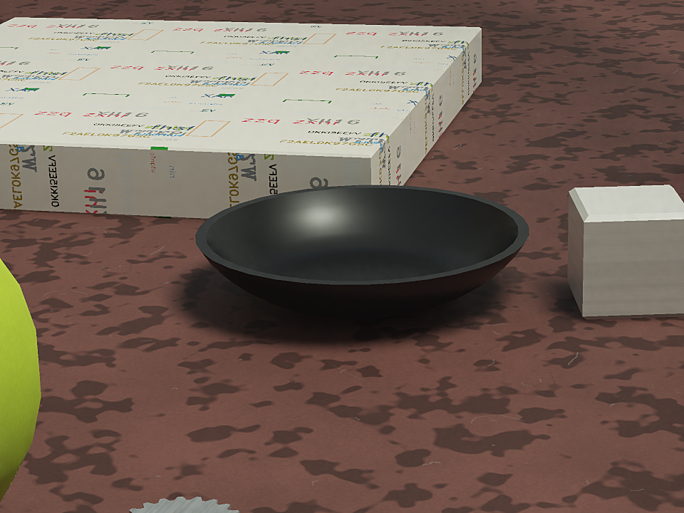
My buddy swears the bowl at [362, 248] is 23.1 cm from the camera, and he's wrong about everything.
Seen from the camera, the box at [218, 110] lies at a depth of 63.4 cm.
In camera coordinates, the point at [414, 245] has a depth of 54.6 cm.
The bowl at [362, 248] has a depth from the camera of 54.8 cm.
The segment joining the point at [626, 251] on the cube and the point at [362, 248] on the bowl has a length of 9 cm.
